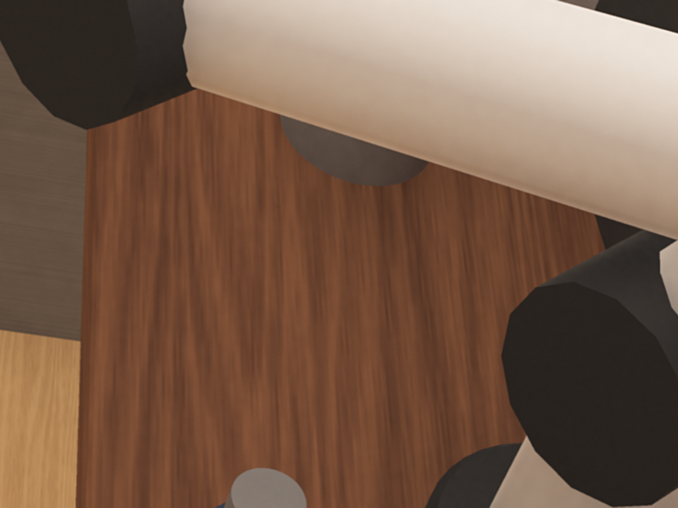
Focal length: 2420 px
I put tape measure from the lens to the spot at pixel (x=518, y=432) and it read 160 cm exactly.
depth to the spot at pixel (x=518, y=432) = 160 cm
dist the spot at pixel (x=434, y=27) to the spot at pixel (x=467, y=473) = 34.6 cm
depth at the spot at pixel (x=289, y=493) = 129.7 cm
